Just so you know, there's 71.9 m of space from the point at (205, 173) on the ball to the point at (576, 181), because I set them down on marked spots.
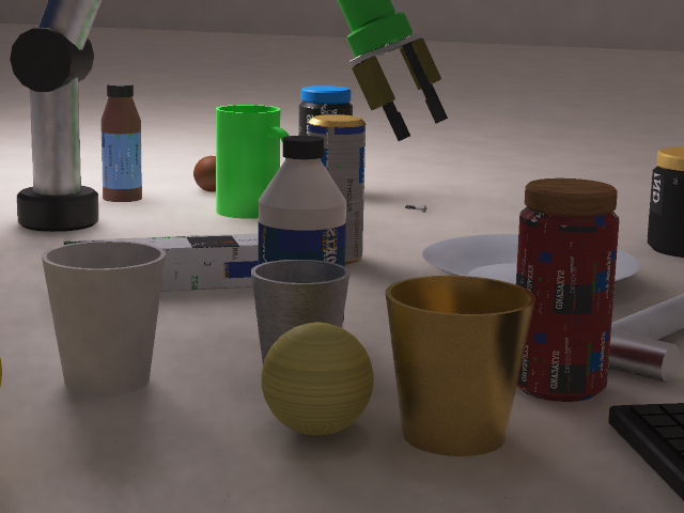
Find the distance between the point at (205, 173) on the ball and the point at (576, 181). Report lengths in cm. 71.9 m can't be right. It looks like about 71.9 cm.
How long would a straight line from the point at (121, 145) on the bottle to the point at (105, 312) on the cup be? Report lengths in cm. About 64.5 cm
